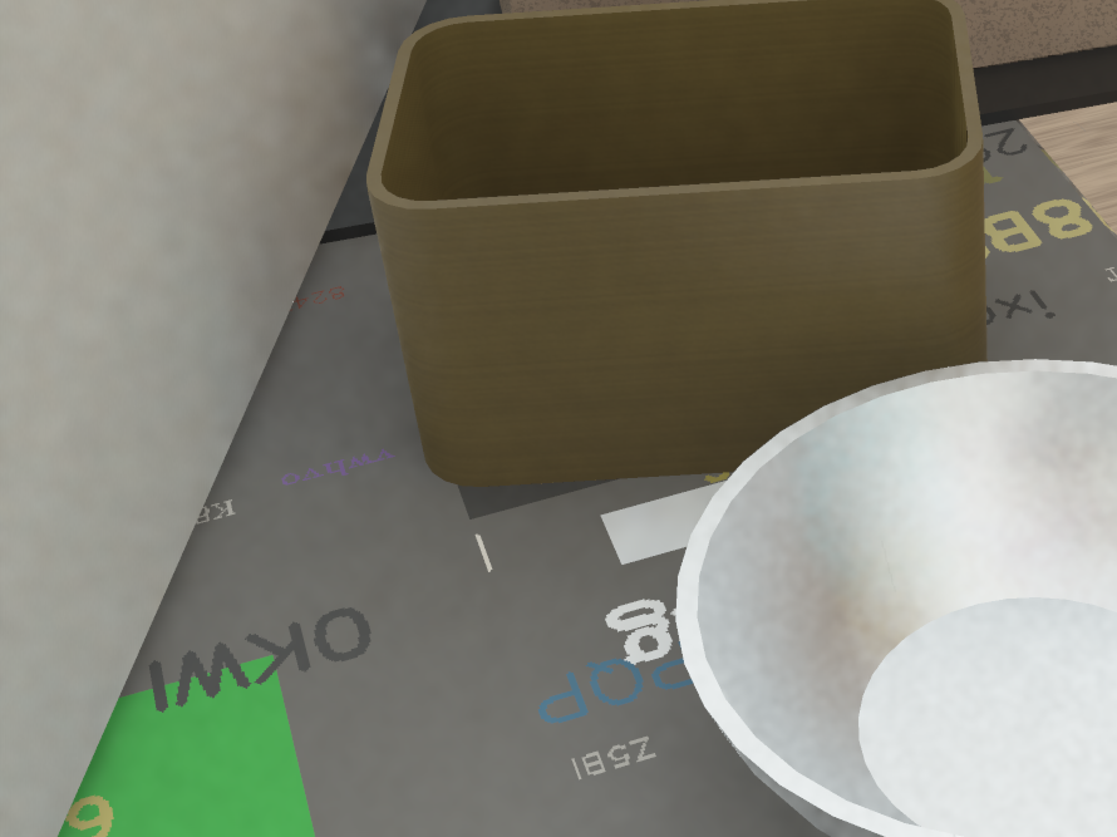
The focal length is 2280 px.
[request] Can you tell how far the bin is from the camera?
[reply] 365 mm
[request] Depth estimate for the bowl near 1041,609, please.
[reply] 353 mm
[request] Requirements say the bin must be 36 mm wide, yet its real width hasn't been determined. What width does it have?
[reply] 97 mm
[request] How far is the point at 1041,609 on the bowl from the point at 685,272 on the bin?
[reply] 77 mm
